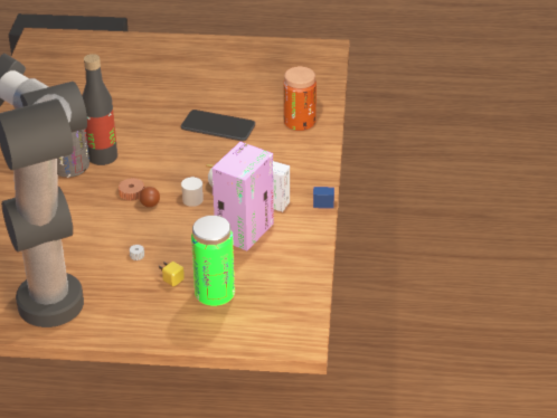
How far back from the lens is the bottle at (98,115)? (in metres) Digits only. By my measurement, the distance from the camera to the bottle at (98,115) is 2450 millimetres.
2.45
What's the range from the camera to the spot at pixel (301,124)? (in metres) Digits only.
2.6
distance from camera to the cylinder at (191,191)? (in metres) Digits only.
2.4
